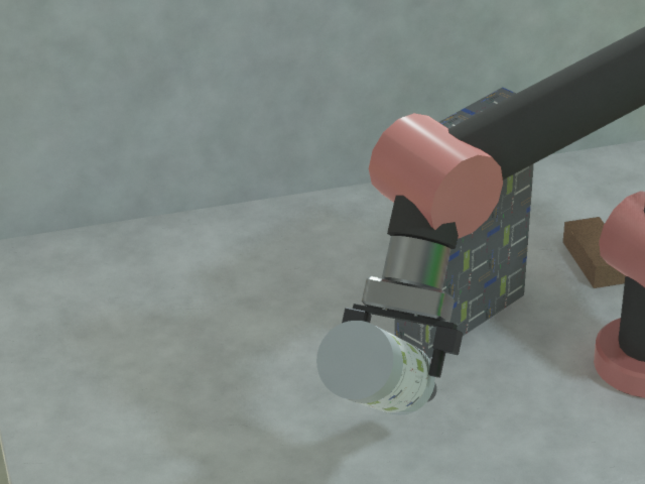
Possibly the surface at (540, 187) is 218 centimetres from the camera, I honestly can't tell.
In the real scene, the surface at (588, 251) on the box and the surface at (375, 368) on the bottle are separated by 66 centimetres, point to point.
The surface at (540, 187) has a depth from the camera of 248 centimetres.
